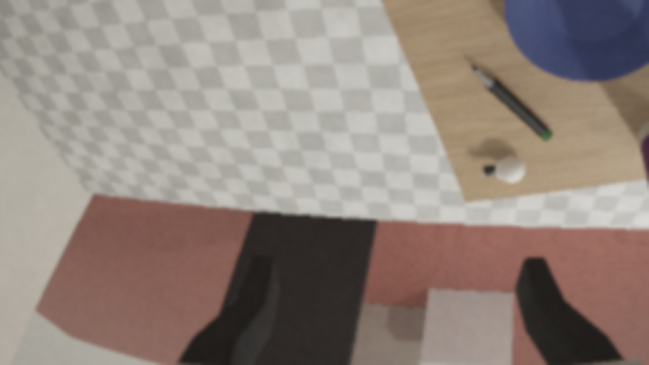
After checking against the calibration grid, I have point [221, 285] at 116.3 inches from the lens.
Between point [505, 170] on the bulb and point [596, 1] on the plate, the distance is 9 inches.
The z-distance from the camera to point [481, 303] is 90.5 inches.
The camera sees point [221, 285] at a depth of 116.3 inches.
